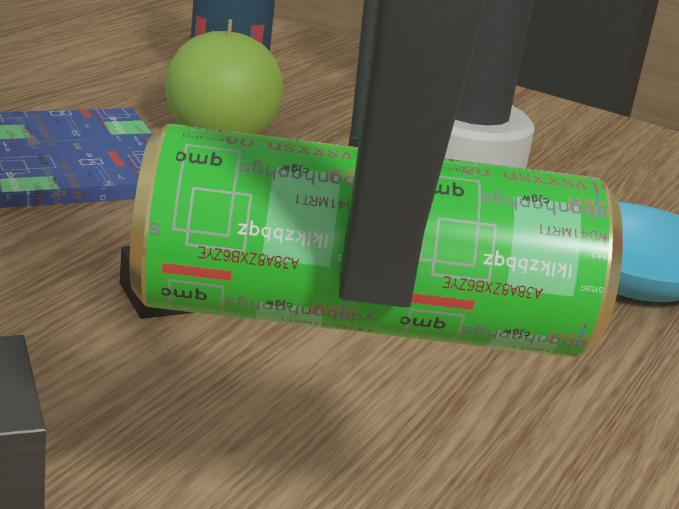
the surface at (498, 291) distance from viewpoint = 32.5cm
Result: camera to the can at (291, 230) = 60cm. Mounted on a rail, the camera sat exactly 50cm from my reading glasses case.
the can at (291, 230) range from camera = 60cm
